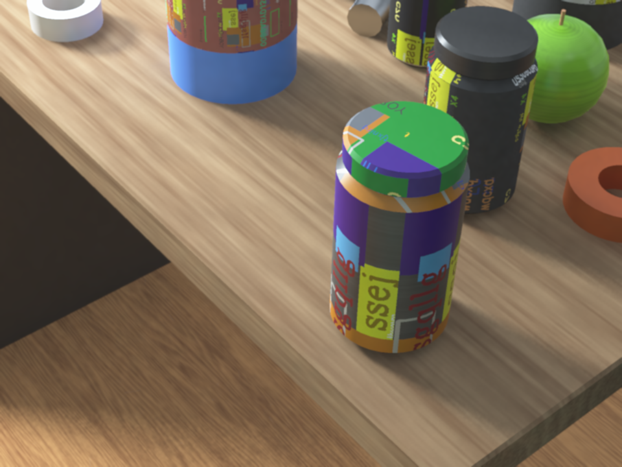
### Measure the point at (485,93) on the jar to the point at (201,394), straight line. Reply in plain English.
roughly 1.162 meters

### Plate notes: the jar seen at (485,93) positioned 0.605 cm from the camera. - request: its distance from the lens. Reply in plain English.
About 0.605 meters, going by the photo. Is 0.605 cm a typo?

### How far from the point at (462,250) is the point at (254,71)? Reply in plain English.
Somewhere around 0.192 meters.

